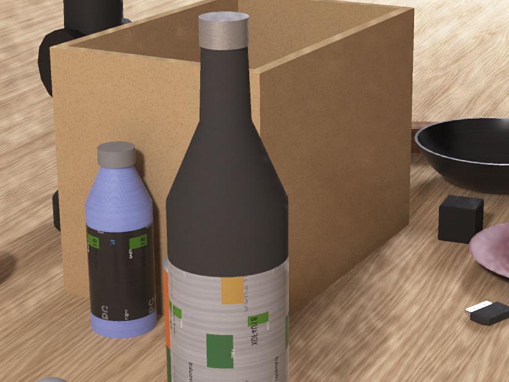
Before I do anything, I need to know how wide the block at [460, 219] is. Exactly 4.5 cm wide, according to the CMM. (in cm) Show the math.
True size: about 4.5 cm (as stated)
There's nothing to calculate: the width is 4.5 cm.
